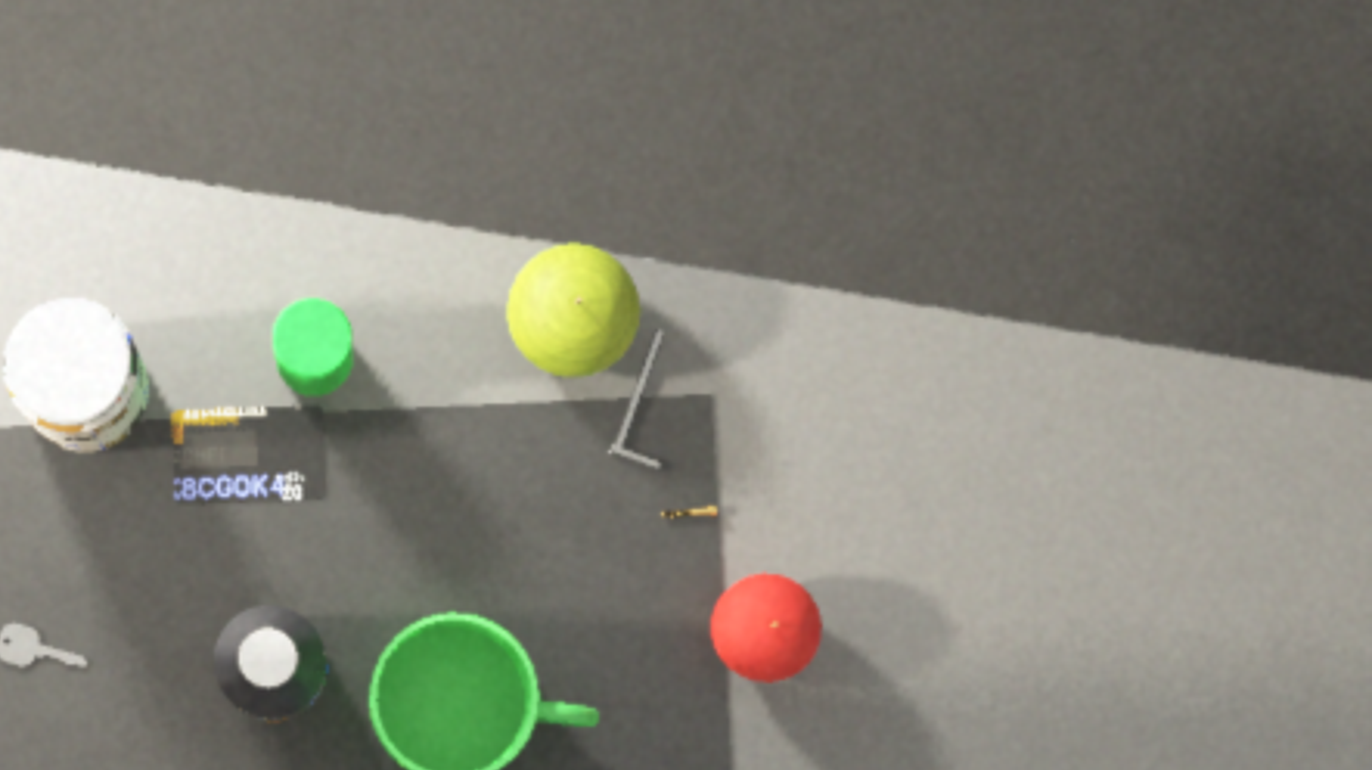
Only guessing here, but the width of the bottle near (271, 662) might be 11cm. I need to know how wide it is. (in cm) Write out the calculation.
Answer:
Depth ≈ 182.4 cm
Opposite edges: (215, 664), (324, 664)
Apparent span = 324 - 215 = 109 px
Focal length ≈ 3420 px
Real span = depth · apparent span / focal length = 182.4 · 109 / 3420 = 5.8 cm
